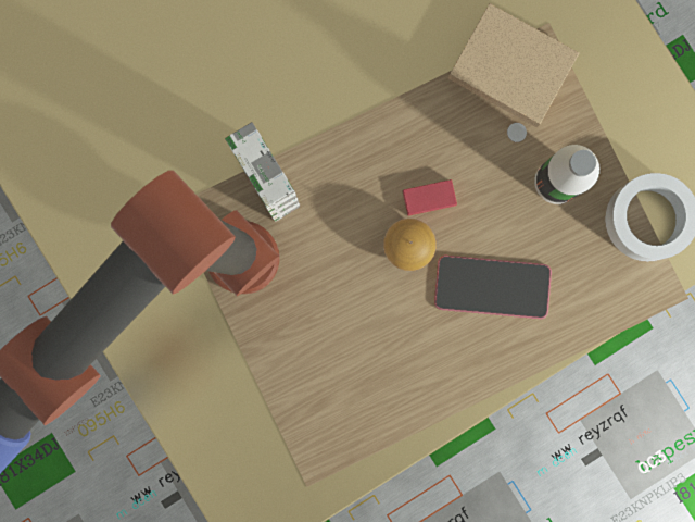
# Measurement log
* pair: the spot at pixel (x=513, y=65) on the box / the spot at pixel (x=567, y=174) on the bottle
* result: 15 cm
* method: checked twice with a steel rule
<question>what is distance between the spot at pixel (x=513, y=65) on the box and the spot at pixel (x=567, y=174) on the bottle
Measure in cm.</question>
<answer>No need to estimate: it's 15 cm.</answer>
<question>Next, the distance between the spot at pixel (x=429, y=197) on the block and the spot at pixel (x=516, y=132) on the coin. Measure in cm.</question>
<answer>I get 11 cm.</answer>
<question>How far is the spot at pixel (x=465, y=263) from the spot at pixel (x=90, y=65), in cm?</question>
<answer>Straight line: 41 cm.</answer>
